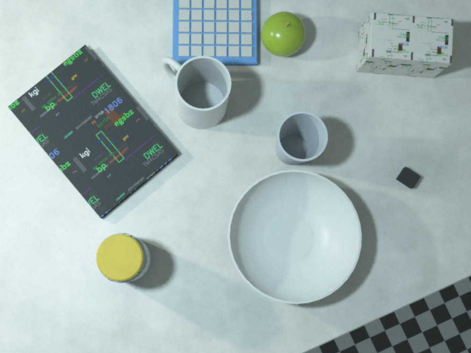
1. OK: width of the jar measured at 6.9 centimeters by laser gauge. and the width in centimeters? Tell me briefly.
6.9 centimeters
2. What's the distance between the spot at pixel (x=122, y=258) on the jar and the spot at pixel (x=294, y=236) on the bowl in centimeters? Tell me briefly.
Straight line: 26.2 centimeters.
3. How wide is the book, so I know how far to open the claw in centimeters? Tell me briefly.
14.5 centimeters
